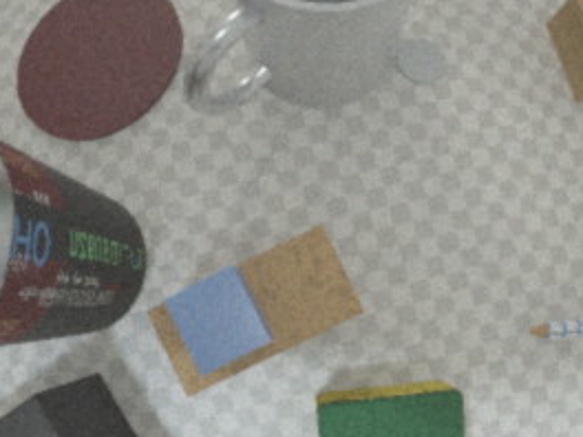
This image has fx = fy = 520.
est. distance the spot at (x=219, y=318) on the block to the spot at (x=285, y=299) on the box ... 28mm
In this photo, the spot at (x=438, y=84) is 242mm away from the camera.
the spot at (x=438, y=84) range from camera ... 242mm
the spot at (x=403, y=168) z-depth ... 236mm
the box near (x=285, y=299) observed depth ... 179mm
